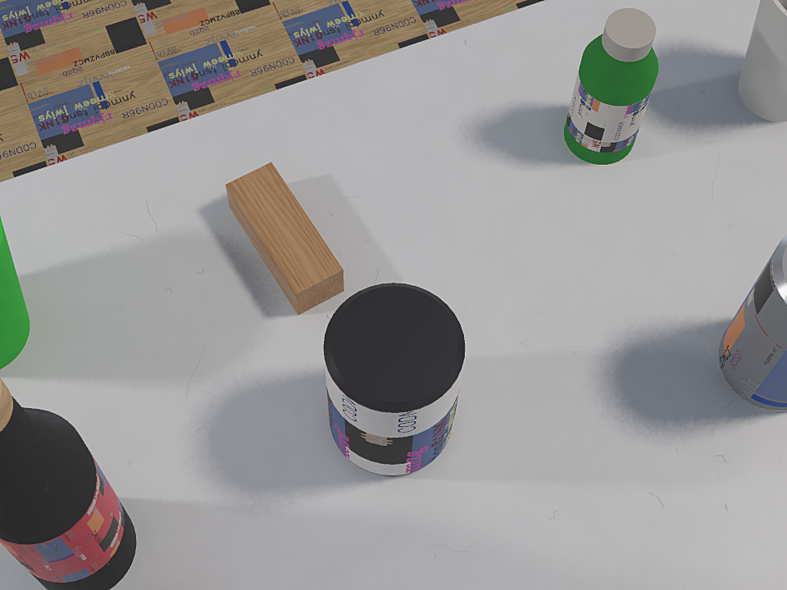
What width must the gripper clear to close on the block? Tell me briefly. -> 0.038 metres
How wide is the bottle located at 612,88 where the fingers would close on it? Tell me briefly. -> roughly 0.047 metres
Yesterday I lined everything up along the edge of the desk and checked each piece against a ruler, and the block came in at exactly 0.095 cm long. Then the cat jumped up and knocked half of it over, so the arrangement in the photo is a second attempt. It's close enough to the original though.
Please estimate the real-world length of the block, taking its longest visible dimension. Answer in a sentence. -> Roughly 0.095 metres. The 0.095 cm figure must have the wrong number or unit.
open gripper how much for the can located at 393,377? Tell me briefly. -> Probably around 0.071 metres.
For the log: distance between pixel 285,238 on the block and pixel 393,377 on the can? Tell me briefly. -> Roughly 0.163 metres in a straight line.
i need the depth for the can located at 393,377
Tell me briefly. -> Somewhere near 0.634 metres.
